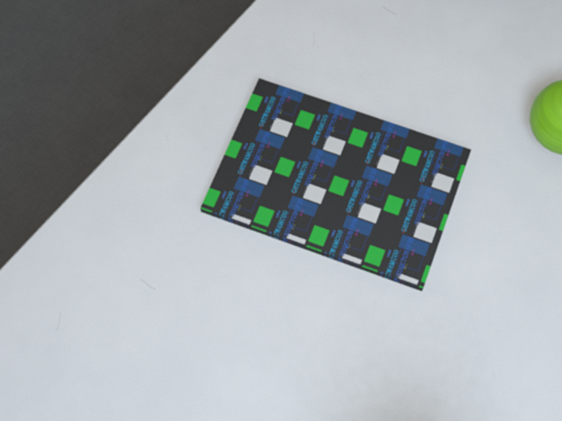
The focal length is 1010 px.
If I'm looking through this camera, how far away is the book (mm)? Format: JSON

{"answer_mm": 926}

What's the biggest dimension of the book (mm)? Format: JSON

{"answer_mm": 213}

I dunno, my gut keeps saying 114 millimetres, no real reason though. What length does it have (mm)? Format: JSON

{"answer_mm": 213}

